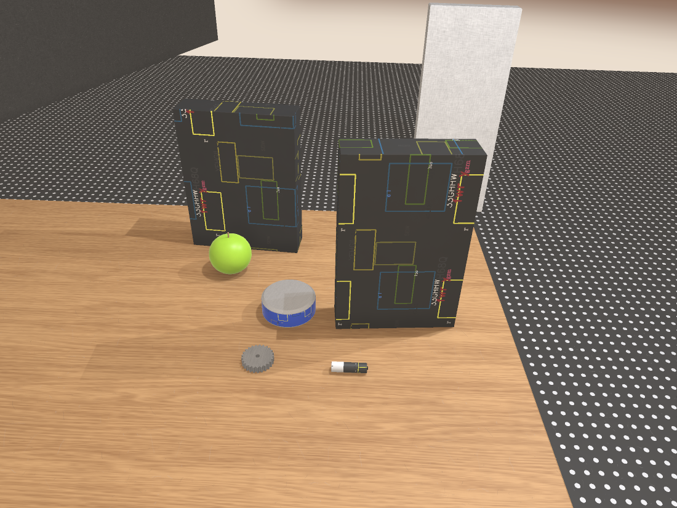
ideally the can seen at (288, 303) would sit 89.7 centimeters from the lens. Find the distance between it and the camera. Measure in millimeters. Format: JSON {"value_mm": 798}
